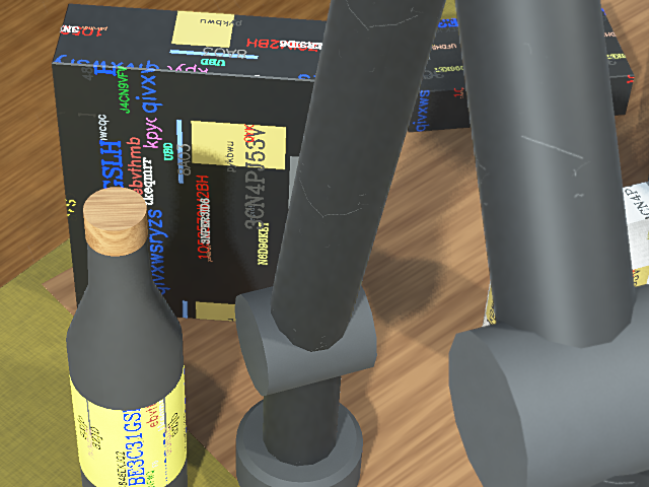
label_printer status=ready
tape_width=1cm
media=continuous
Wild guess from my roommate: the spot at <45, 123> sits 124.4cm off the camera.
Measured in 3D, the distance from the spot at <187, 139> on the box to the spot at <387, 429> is 21.5cm.
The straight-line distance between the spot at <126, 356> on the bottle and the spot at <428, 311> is 28.8cm.
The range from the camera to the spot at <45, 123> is 225.5cm.
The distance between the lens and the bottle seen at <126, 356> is 79.2cm.
